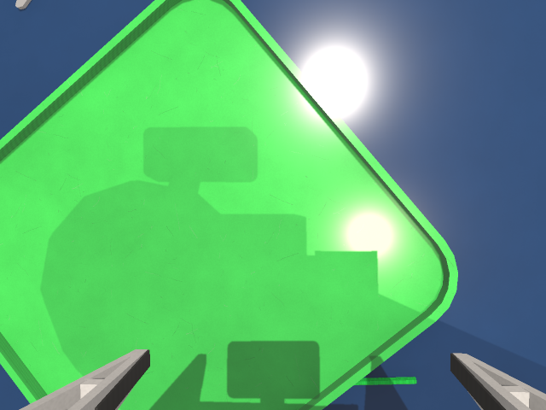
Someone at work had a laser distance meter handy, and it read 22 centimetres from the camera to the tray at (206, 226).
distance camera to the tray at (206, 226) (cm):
22
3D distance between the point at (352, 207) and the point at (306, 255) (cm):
3.7
